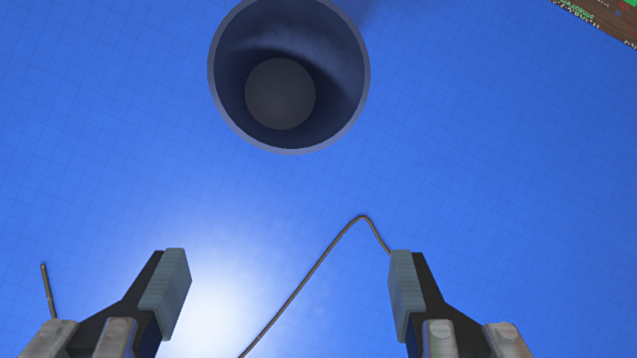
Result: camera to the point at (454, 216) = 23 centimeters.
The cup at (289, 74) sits 20.4 centimeters from the camera.
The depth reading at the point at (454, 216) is 23 centimeters.
